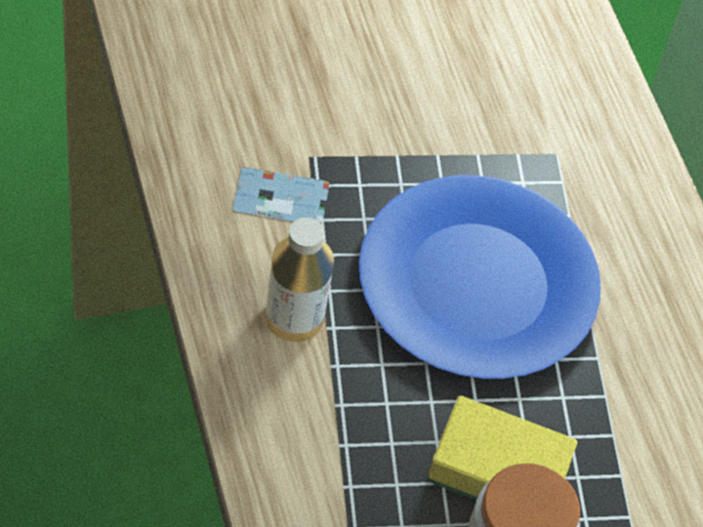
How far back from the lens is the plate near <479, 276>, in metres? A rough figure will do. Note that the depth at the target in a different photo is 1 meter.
The camera sees the plate near <479, 276> at a depth of 1.7 meters.
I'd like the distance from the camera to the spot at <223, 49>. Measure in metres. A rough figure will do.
The z-distance from the camera to the spot at <223, 49> is 1.8 meters.
